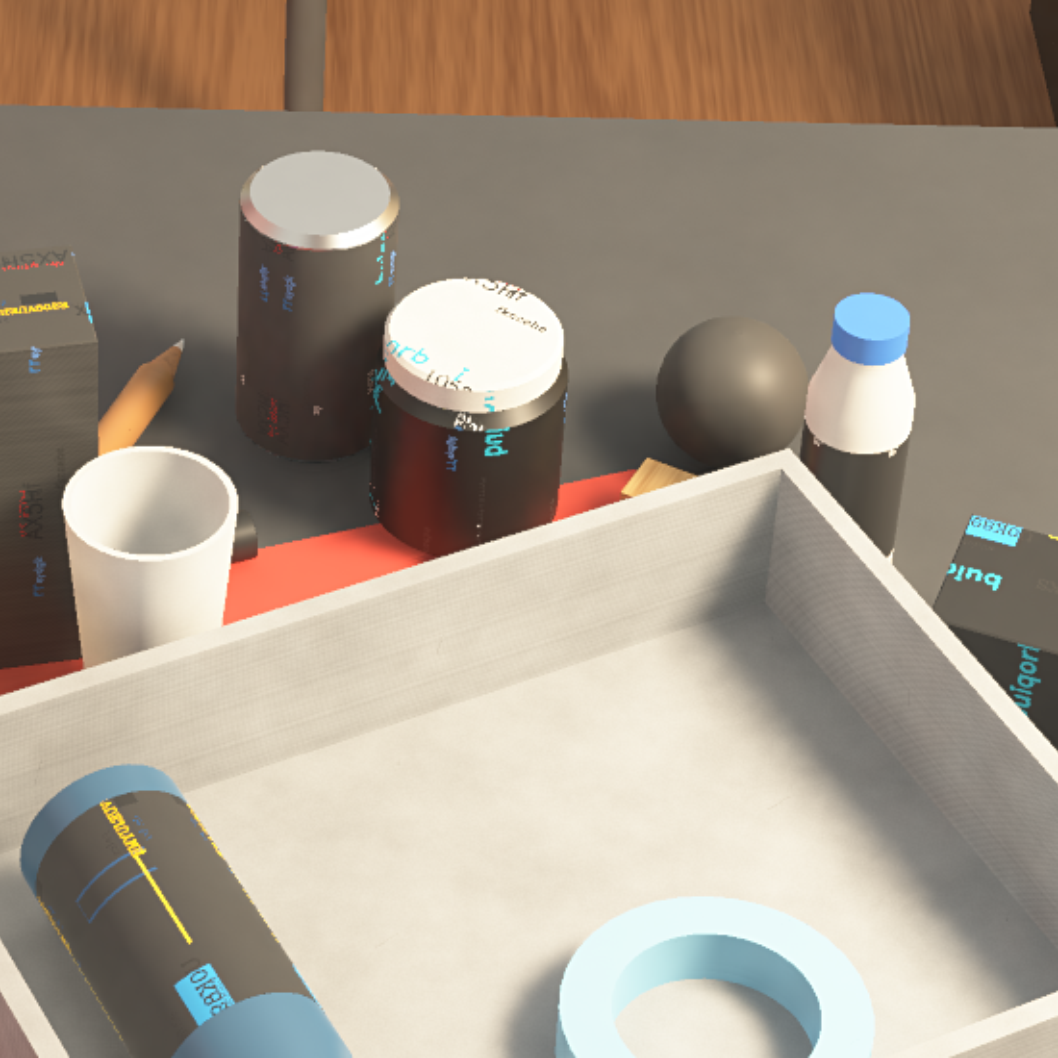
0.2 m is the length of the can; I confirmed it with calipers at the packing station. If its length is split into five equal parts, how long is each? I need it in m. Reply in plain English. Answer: Going by the figure you gave, it's 0.04 m.
